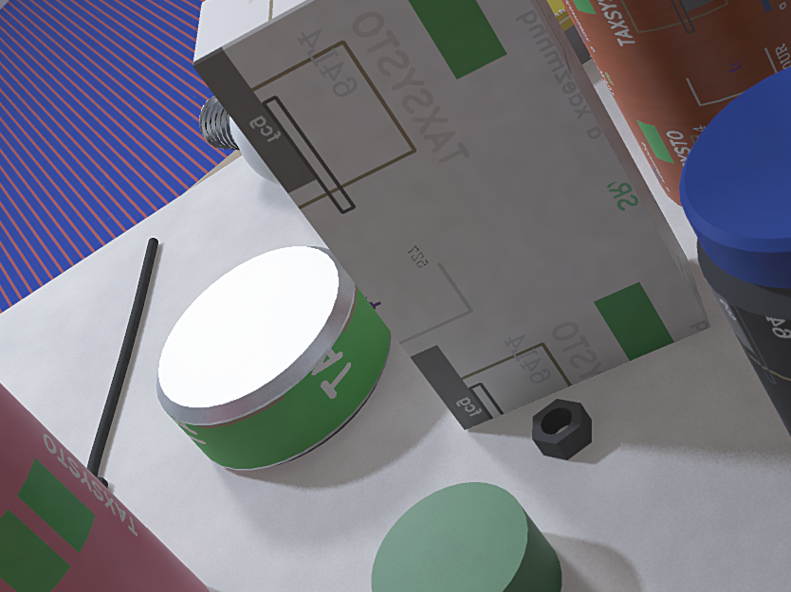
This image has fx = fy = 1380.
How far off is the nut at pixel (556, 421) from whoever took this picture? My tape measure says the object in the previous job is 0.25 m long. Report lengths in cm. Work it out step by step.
True size ≈ 1.8 cm
Edges: (537, 447), (585, 411)
Size in the image = √((585 - 537)² + (447 - 411)²) = 60 px
Depth = focal length · true size / size in the image = 1380 · 1.8 / 60 = 41.4 cm
